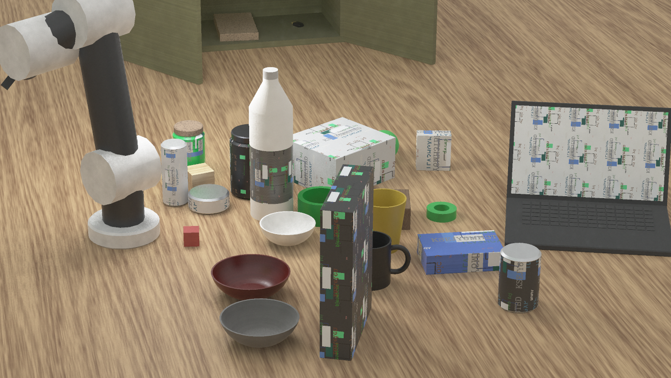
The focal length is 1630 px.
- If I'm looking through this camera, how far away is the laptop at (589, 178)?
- 337 cm
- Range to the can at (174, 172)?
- 333 cm
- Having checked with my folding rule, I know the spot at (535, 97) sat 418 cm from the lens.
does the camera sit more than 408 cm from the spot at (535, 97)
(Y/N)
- Y
